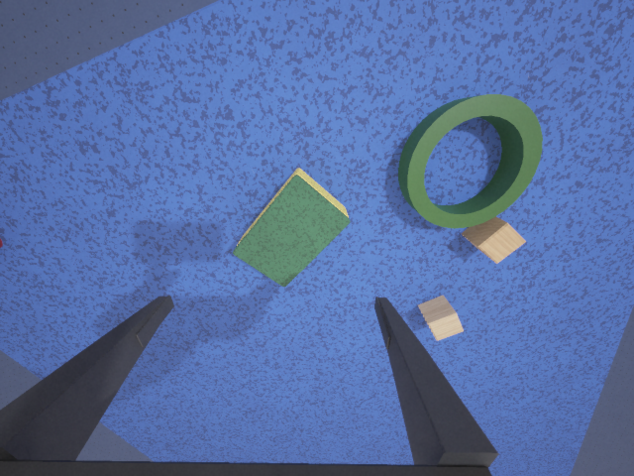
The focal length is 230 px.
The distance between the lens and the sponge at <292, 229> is 0.196 m.
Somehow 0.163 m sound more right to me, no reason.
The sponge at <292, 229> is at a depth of 0.196 m.
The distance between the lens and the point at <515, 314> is 0.289 m.
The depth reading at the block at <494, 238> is 0.207 m.
